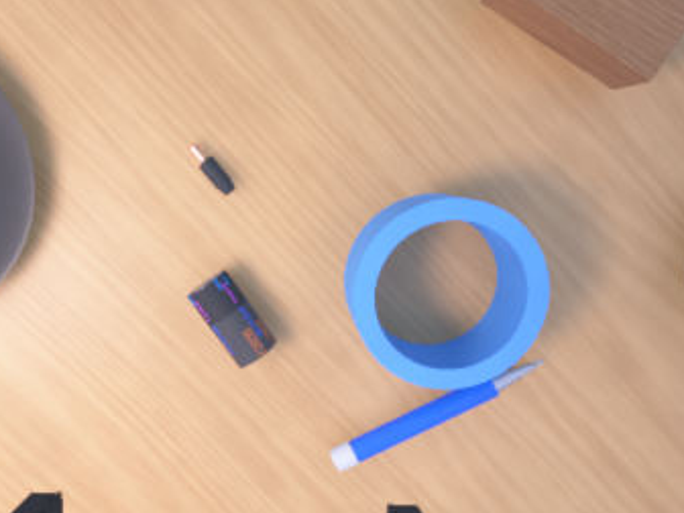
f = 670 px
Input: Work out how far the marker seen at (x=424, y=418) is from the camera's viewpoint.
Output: 38.6 cm.
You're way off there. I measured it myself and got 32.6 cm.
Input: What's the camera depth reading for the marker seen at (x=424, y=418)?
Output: 32.6 cm.
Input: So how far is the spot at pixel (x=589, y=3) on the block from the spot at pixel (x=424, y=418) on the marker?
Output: 19.1 cm.
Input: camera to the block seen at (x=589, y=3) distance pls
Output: 28.5 cm.
